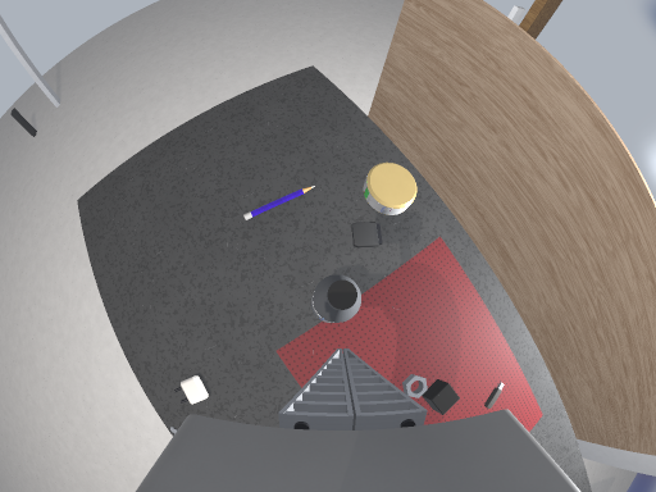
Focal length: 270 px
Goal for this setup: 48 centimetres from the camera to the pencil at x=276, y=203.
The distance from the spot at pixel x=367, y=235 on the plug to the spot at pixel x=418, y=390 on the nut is 25 centimetres.
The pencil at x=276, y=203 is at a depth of 41 centimetres.
